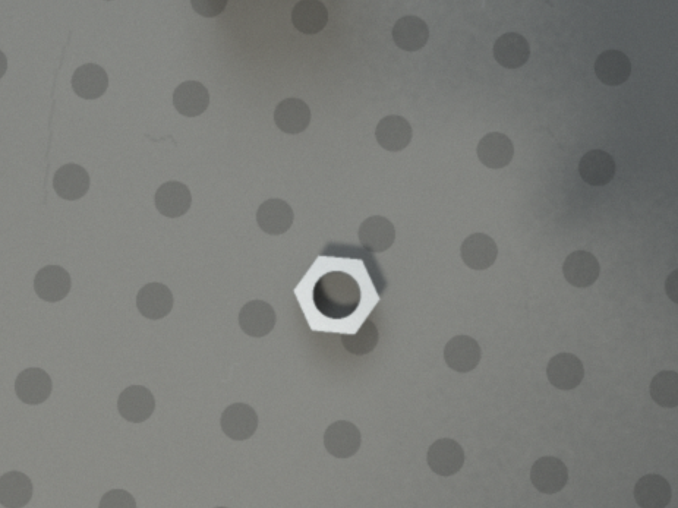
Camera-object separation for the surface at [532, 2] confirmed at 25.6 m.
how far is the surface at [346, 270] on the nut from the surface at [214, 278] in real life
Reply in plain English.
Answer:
Close to 3 cm.
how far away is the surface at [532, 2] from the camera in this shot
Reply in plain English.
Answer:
25.6 m can't be right. It looks like about 25.6 cm.
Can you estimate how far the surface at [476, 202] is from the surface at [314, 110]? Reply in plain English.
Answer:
roughly 4.2 cm
